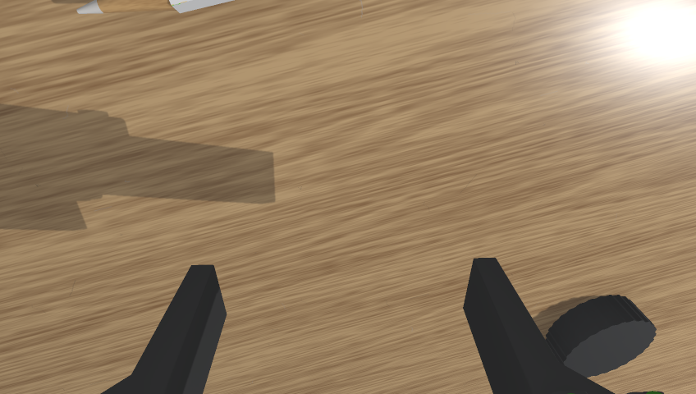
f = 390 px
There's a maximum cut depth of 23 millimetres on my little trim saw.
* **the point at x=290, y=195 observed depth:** 143 millimetres.
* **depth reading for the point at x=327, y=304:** 183 millimetres.
